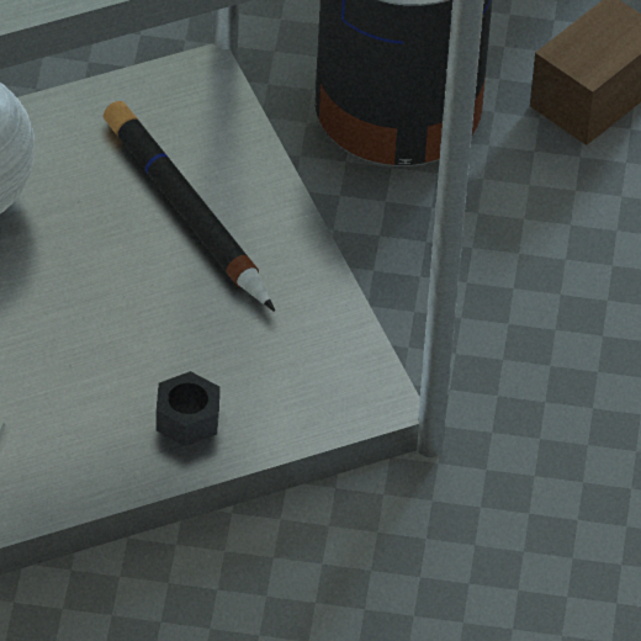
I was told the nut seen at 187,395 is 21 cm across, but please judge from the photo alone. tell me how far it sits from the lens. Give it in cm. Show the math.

True size ≈ 2.6 cm
Endpoints: (156, 406), (219, 410)
Size in the image = √((219 − 156)² + (410 − 406)²) = 63 px
Focal length ≈ 4990 px
Depth = focal length × true size ÷ size in the image = 4990 × 2.6 ÷ 63 = 205.9 cm
